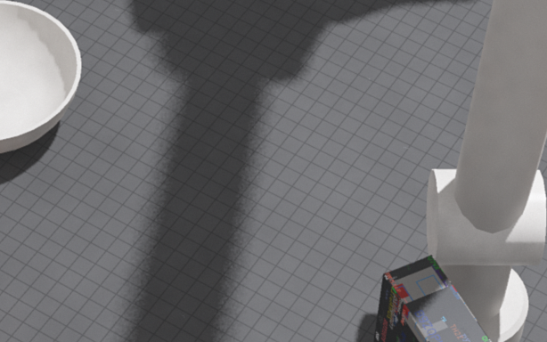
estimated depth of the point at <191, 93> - 145 centimeters
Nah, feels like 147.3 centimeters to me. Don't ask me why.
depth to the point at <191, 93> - 145 centimeters
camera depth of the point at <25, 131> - 135 centimeters
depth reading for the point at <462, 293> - 125.1 centimeters
